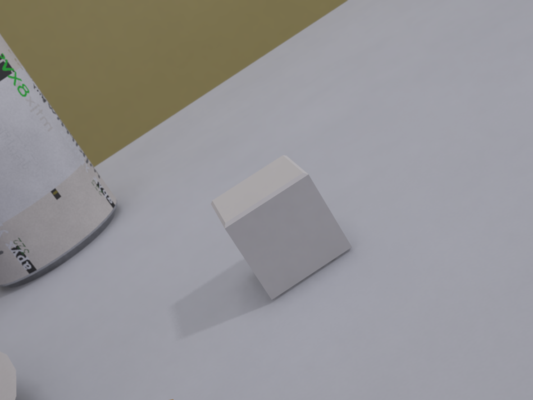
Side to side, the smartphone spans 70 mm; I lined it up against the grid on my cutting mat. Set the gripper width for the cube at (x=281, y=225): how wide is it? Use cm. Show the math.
Depth ≈ 23.3 cm
Endpoints: (240, 252), (322, 199)
Size in the image = √((322 − 240)² + (252 − 199)²) = 98 px
Focal length ≈ 810 px
True size = depth × size in the image / focal length = 23.3 × 98 / 810 = 2.8 cm
